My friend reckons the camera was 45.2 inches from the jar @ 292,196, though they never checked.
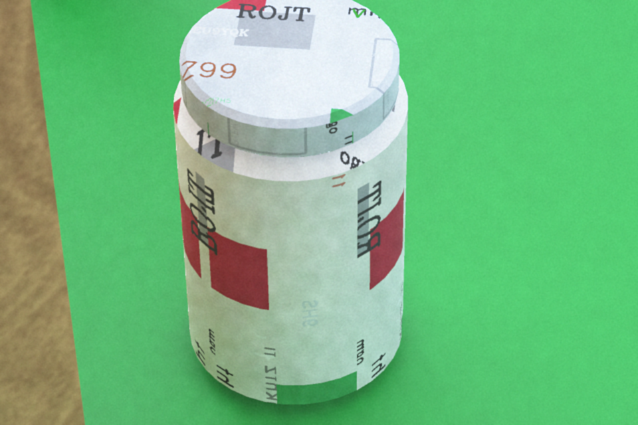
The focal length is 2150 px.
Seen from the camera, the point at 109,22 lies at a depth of 33.6 inches.
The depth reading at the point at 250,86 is 24.8 inches.
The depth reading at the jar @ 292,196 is 25 inches.
